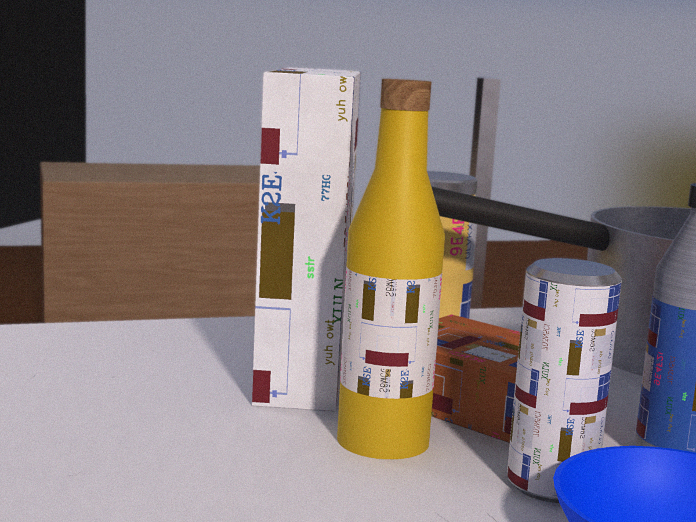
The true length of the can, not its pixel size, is 139 millimetres.
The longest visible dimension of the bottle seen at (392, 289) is 232 millimetres.
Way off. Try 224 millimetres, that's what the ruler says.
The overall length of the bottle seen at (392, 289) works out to 224 millimetres.
